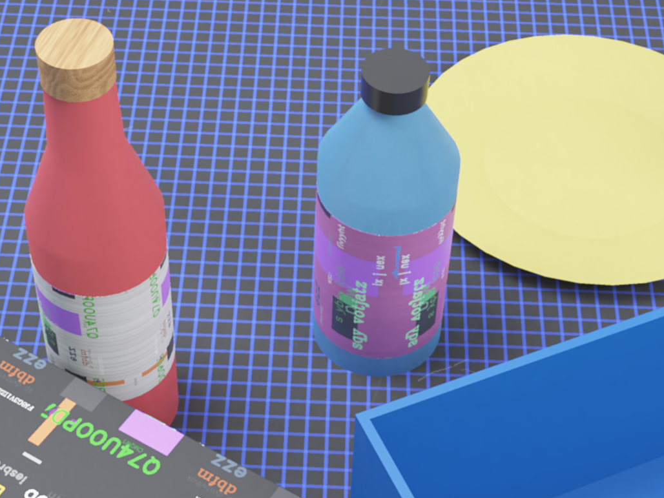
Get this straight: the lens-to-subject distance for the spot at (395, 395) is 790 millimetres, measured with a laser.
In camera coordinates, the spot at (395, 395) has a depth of 790 millimetres.
